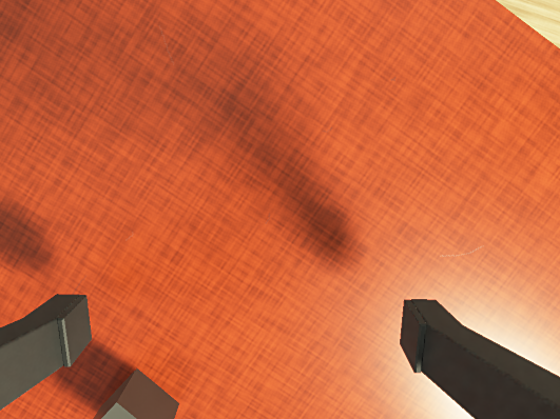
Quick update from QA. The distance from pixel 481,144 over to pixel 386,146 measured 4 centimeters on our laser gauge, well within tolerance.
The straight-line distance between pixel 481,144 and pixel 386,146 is 4 centimeters.
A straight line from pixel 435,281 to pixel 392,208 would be 3.8 centimeters long.
